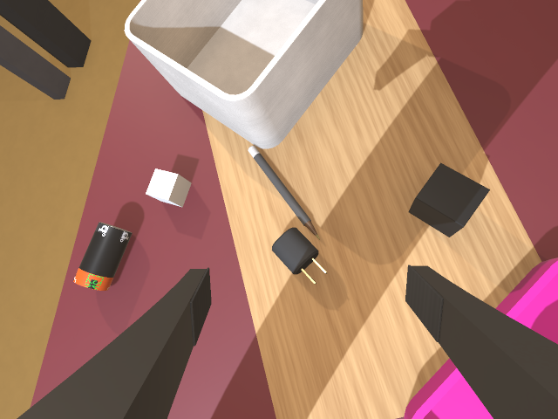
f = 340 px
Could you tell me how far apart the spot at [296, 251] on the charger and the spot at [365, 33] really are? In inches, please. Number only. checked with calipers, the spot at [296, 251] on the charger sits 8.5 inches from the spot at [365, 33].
8.5
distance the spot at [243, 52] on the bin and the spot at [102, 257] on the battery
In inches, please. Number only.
9.3
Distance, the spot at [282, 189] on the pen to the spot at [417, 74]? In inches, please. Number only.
6.1
